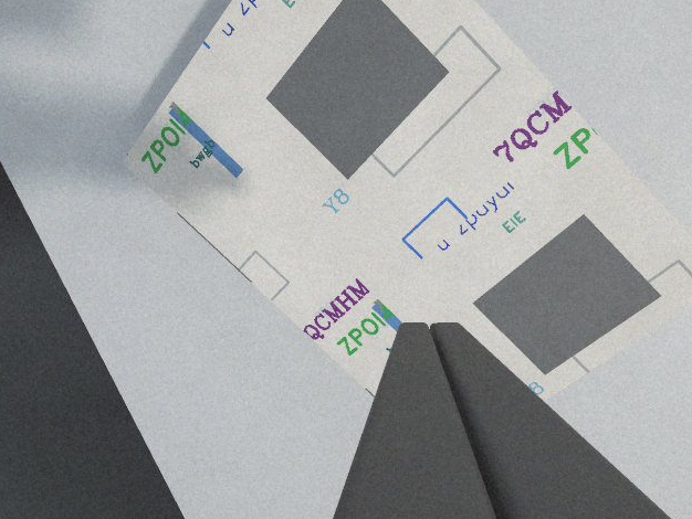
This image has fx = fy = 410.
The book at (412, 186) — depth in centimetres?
17.2

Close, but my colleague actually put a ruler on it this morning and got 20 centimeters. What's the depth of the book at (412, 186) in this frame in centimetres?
20

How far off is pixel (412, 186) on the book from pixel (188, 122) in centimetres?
11.7

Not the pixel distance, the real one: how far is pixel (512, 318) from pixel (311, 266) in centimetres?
10.7

